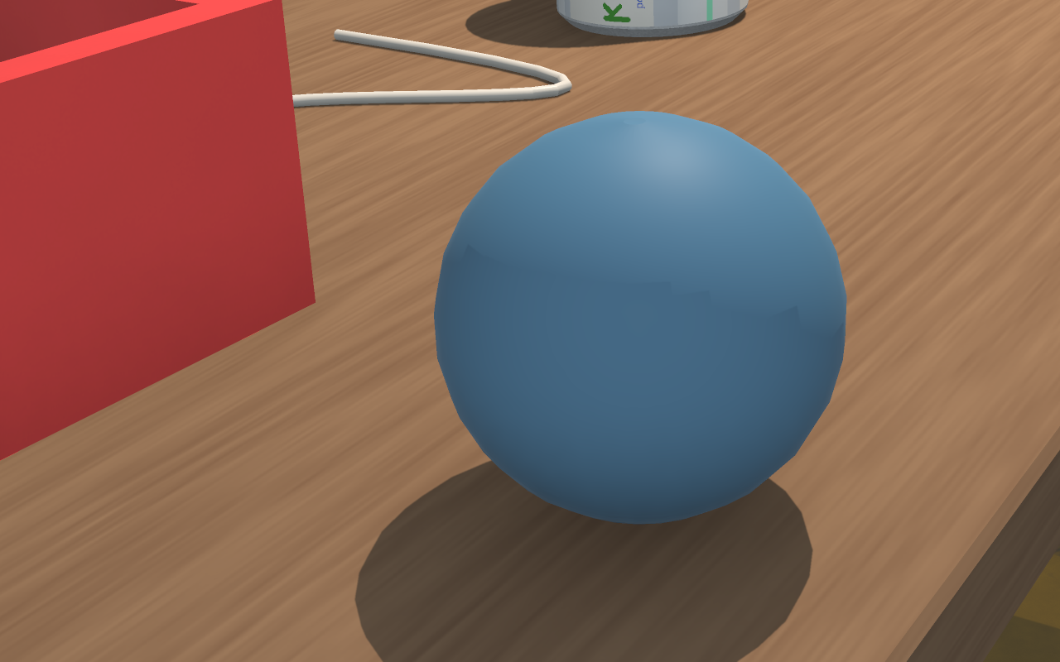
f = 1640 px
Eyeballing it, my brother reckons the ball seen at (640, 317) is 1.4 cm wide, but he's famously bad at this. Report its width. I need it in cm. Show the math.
Depth ~ 28.1 cm
Edges: (447, 385), (835, 248)
Size in the image = sqrt((835 - 447)**2 + (385 - 248)**2) = 411 px
Real size = depth * size in the image / focal length = 28.1 * 411 / 1640 = 7.0 cm
